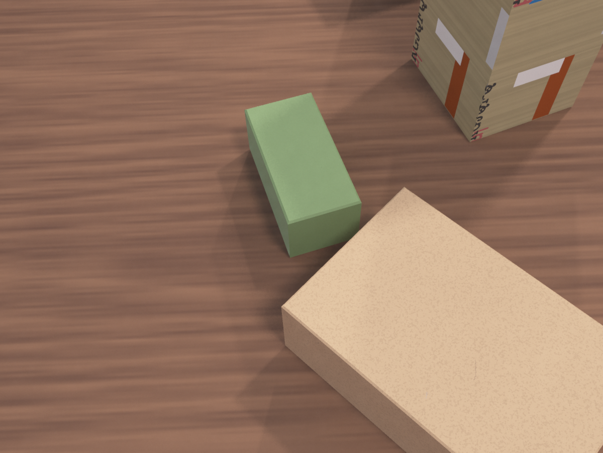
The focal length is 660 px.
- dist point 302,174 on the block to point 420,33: 124 mm
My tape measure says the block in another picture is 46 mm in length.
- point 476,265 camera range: 276 mm
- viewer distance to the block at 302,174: 314 mm
